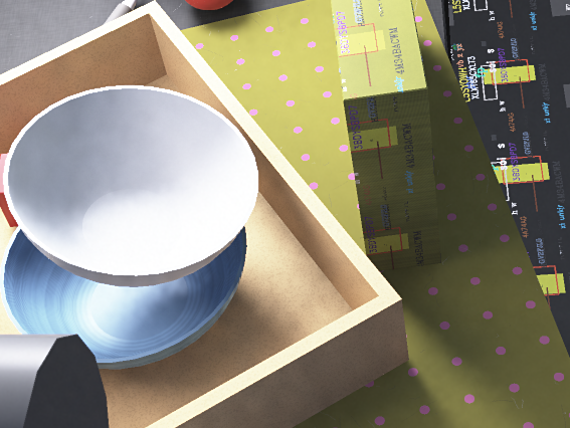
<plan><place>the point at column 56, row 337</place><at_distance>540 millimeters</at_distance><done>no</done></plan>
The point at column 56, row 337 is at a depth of 477 millimeters.
